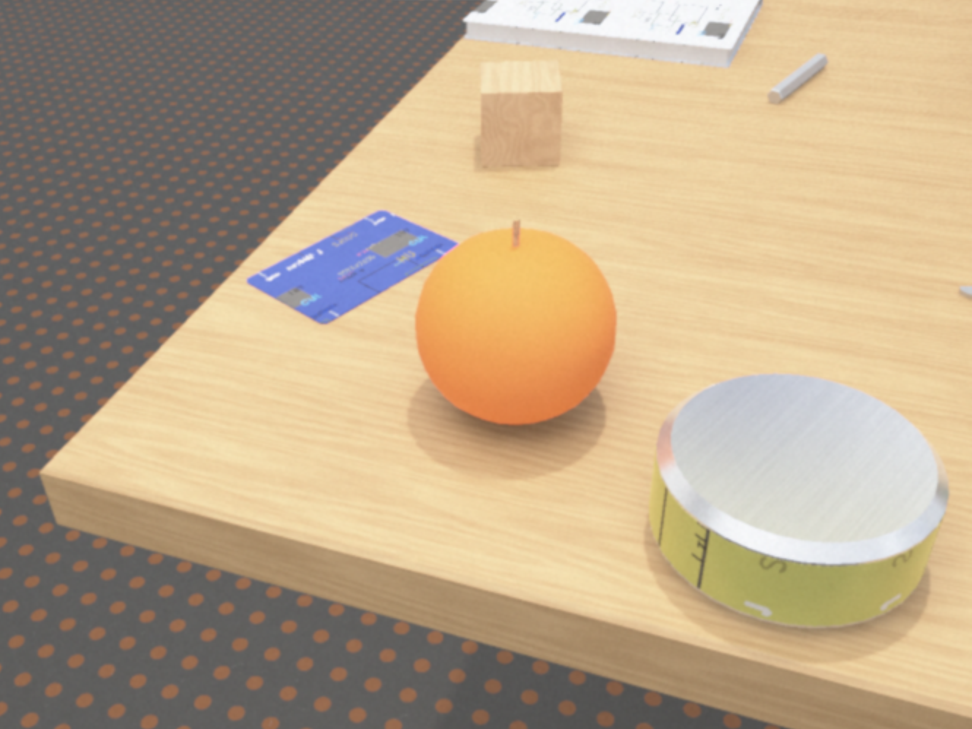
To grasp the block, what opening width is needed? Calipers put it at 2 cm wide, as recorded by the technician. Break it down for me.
Physical size = 2.0 cm (your figure)
There's nothing to calculate: the width is 2.0 cm.
